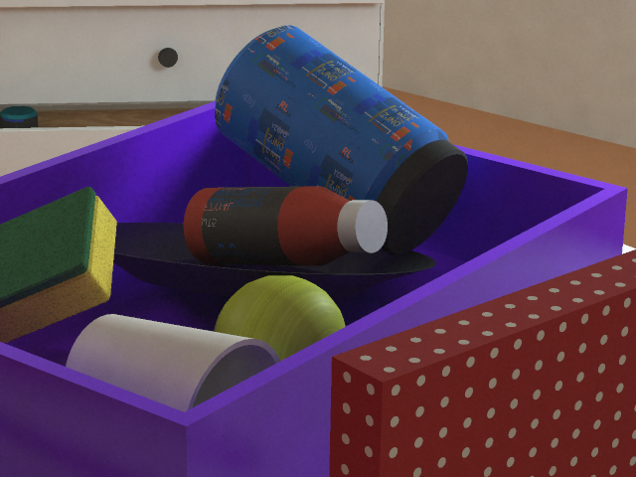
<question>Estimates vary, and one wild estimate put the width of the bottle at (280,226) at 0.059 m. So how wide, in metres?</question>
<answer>0.045 m.</answer>
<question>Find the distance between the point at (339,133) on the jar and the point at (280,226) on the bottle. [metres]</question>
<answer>0.073 m.</answer>
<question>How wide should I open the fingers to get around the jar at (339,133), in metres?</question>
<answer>0.076 m.</answer>
